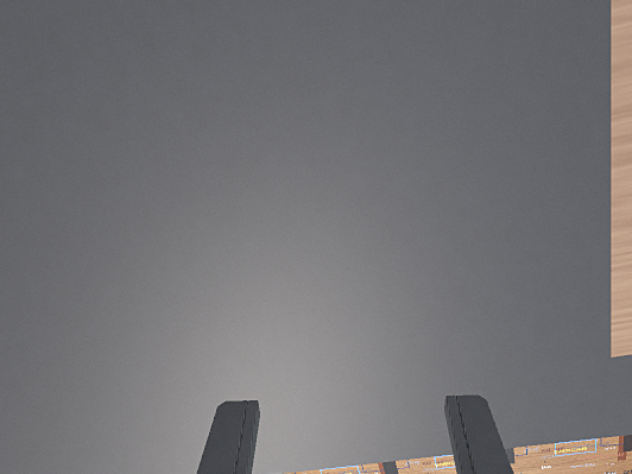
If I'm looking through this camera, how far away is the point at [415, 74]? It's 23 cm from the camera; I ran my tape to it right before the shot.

23 cm

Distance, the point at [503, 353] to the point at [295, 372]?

12.2 cm

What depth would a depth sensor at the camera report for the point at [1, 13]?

23 cm

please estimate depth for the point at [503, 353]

31.1 cm

